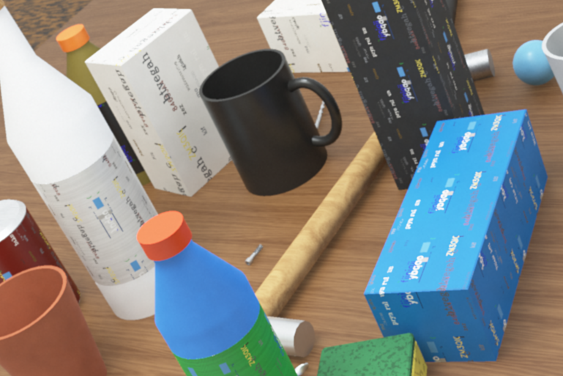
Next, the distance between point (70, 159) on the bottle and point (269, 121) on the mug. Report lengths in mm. 199
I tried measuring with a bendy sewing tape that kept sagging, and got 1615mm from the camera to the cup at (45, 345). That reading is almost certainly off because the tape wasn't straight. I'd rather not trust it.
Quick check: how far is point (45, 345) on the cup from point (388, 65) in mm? 343
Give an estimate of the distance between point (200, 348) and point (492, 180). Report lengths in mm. 254
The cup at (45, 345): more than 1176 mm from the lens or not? No
